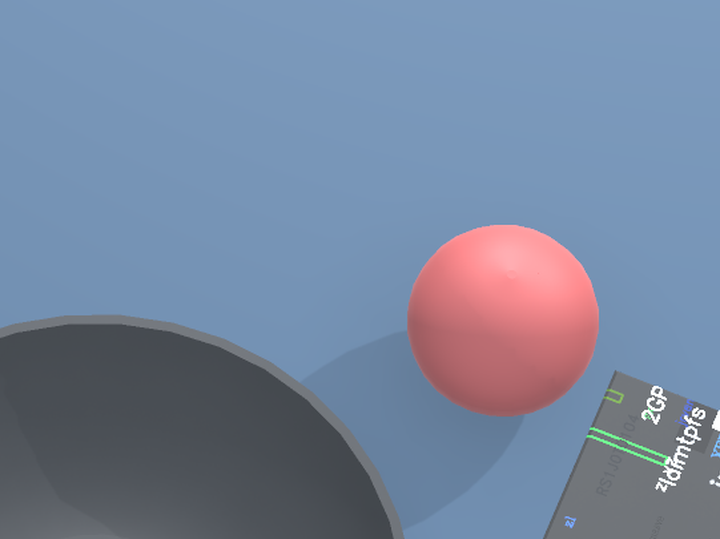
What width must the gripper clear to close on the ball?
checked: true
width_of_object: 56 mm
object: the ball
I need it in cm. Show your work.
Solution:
True size ≈ 5.6 cm (from the question)
So the width is 5.6 cm.
